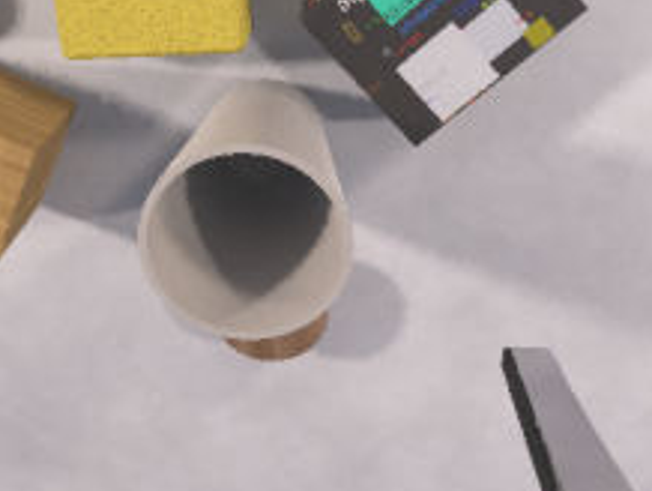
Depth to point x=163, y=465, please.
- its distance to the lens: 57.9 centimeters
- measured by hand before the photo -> The camera is 57.9 centimeters from point x=163, y=465.
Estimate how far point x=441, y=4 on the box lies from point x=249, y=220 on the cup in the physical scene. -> Straight line: 14.2 centimeters.
